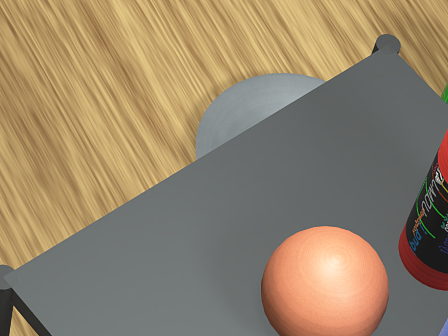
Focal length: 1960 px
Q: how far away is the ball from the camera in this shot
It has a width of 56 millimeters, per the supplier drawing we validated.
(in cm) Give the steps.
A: Physical size = 5.6 cm (your figure)
Endpoints: (280, 245), (370, 335)
Size in the image = √((370 − 280)² + (335 − 245)²) = 127 px
Distance from the camera = focal length × physical size / size in the image = 1960 × 5.6 / 127 = 86.4 cm
